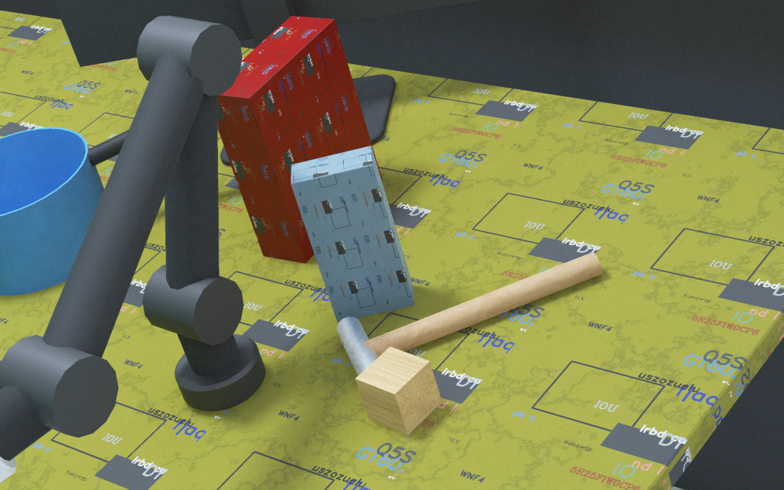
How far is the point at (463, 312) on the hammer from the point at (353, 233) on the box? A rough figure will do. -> 14 cm
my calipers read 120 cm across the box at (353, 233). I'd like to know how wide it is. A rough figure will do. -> It looks closer to 9 cm, so I'd double-check that 120 cm.
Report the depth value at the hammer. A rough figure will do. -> 172 cm
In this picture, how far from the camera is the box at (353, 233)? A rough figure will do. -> 173 cm
